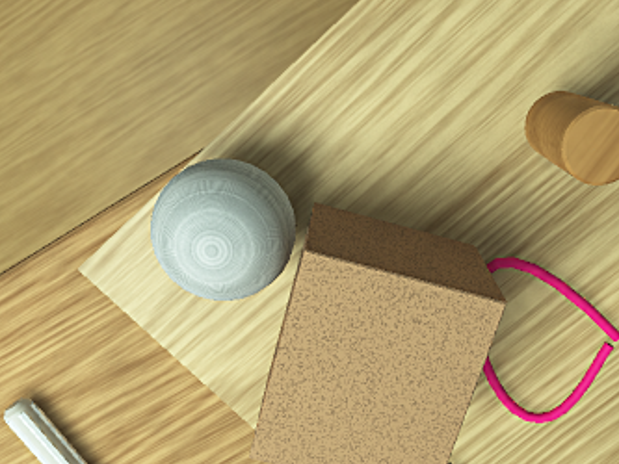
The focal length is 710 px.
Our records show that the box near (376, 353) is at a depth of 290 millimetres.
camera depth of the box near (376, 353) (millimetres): 290
